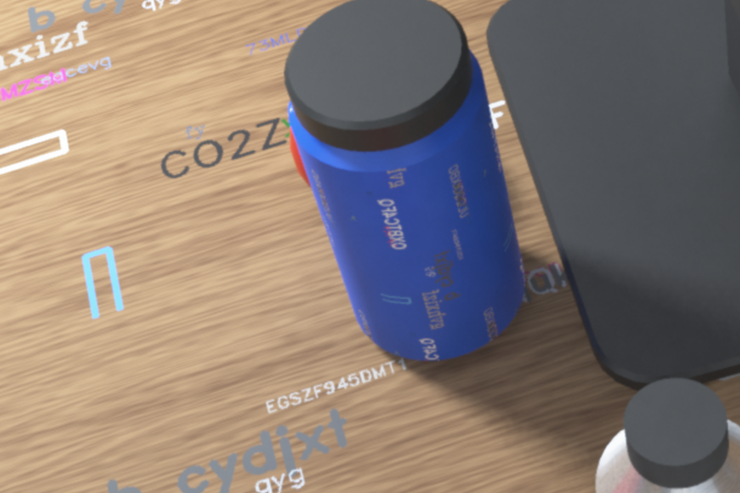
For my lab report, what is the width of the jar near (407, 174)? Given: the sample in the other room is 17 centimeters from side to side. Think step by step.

Distance ~ 62.2 cm
Opposite edges: (318, 207), (498, 147)
Size in the image = sqrt((498 - 318)**2 + (207 - 147)**2) = 190 px
Focal length ~ 1770 px
Real size = distance * size in the image / focal length = 62.2 * 190 / 1770 = 6.7 cm
